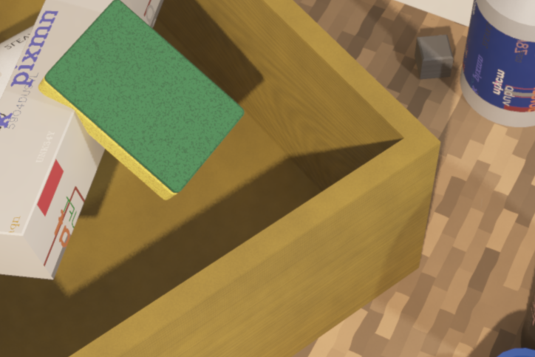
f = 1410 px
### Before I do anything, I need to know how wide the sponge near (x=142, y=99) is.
About 0.061 meters.

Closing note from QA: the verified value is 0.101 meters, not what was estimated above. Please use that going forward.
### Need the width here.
0.101 meters wide.

